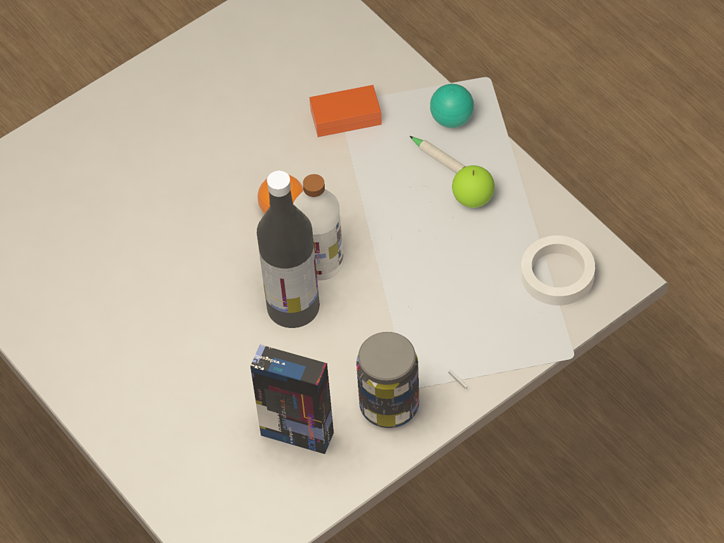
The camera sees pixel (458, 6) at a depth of 4.13 metres.
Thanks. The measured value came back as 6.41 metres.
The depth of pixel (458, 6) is 6.41 metres.
